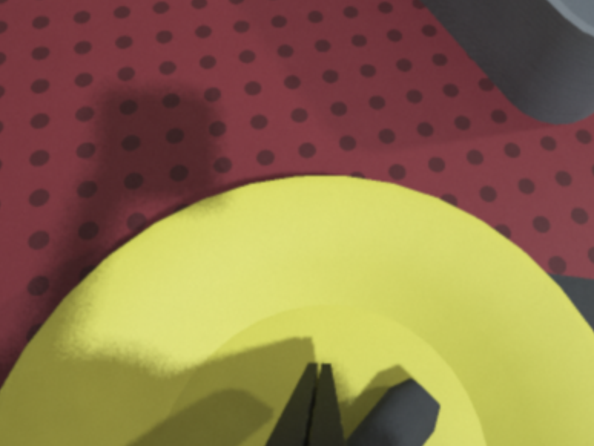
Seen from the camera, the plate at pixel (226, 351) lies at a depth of 5.5 inches.
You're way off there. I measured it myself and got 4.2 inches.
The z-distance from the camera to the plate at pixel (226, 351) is 4.2 inches.
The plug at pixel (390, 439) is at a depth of 3.5 inches.
